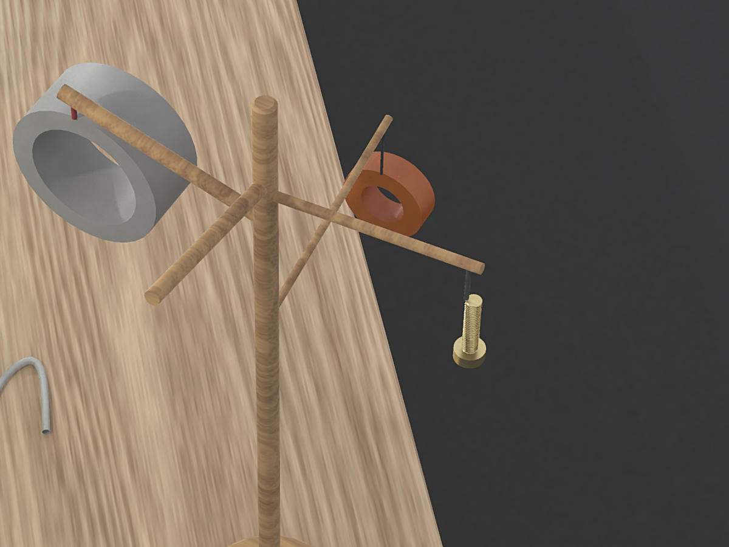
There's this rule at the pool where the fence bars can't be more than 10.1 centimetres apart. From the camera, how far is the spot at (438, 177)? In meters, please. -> 3.08 meters
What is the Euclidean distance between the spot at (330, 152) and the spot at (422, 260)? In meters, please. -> 0.95 meters
